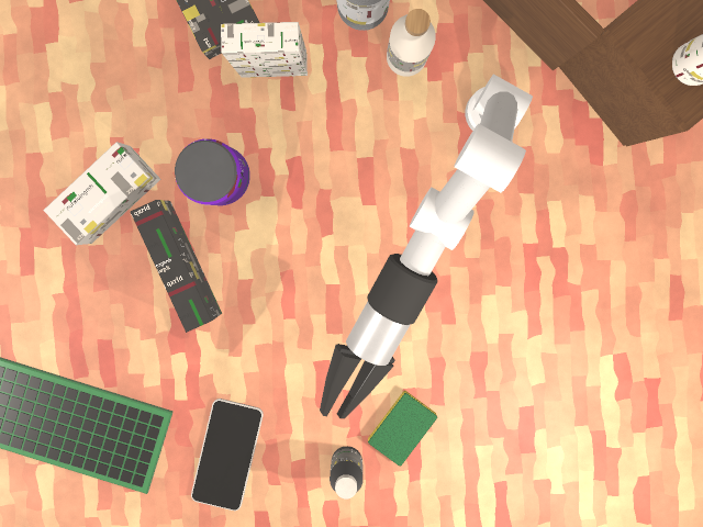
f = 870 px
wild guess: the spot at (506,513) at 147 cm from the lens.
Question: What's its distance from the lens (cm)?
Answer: 133 cm

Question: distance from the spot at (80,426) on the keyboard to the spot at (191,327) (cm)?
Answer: 25 cm

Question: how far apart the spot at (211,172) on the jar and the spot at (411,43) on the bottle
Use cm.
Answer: 31 cm

